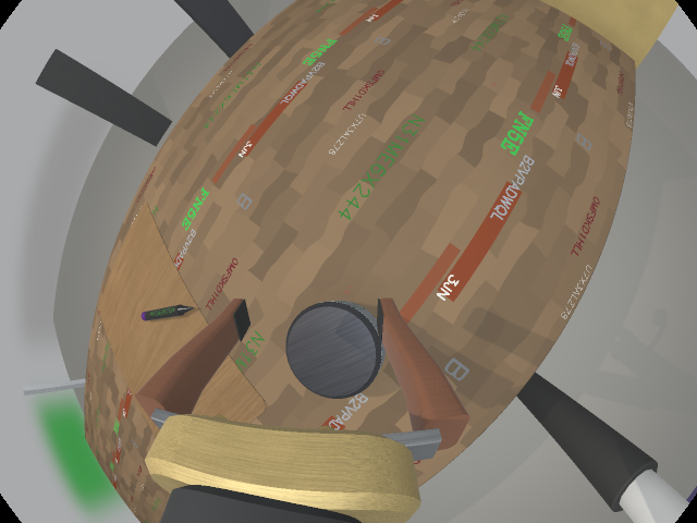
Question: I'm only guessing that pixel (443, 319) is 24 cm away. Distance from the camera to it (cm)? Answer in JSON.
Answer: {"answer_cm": 21.5}

